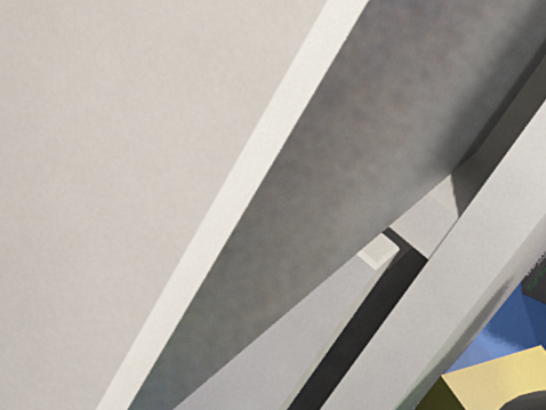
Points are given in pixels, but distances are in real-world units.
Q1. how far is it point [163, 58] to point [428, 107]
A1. ~92 mm

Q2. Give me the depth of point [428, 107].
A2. ~222 mm

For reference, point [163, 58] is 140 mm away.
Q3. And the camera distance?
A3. 140 mm

